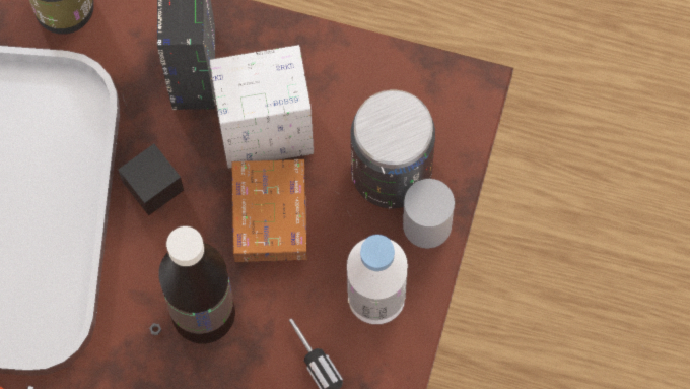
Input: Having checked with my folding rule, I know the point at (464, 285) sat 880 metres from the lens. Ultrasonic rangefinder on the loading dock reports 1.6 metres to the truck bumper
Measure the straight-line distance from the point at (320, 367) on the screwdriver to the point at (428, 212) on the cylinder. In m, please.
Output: It comes to 0.17 metres.
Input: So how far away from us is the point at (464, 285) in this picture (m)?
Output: That 880 metres doesn't fit this picture. I'd estimate 2.99 metres.
